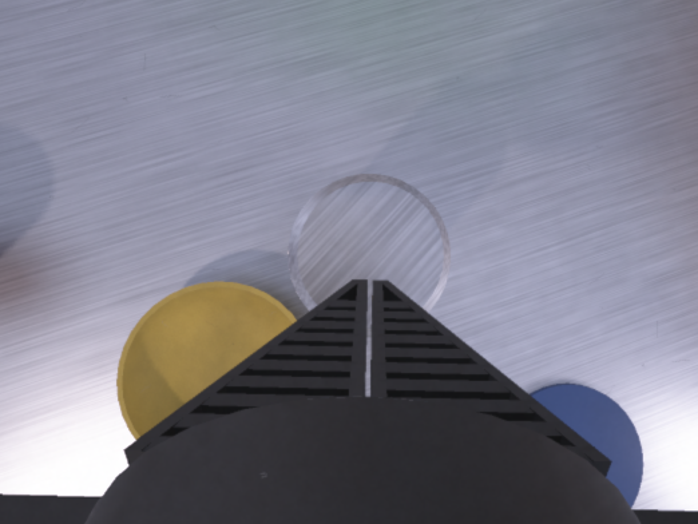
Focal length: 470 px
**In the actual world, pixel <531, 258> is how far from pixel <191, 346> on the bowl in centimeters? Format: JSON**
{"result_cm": 22.8}

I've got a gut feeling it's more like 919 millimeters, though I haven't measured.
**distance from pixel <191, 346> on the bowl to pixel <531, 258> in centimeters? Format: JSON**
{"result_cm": 22.8}

